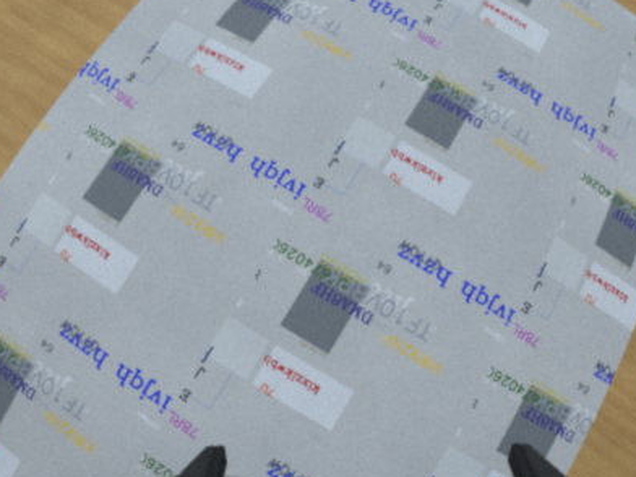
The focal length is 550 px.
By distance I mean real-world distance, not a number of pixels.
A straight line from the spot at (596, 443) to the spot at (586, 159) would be 9.7 centimeters long.
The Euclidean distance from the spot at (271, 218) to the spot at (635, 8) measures 18 centimeters.
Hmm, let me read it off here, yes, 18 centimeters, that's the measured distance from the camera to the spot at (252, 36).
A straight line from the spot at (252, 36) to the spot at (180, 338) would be 10.3 centimeters long.
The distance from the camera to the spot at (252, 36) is 18 centimeters.
